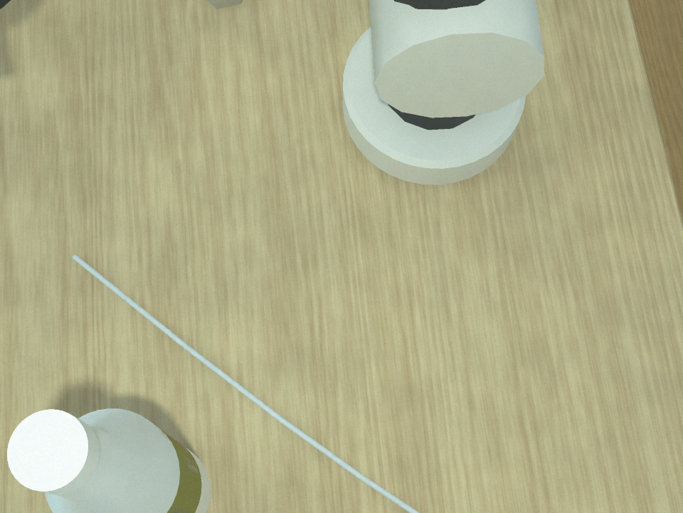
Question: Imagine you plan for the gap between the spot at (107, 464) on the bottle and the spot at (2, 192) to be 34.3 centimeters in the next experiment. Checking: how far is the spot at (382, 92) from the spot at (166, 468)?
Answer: ~23.5 centimeters

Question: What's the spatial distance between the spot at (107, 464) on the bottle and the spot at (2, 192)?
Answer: ~31.4 centimeters

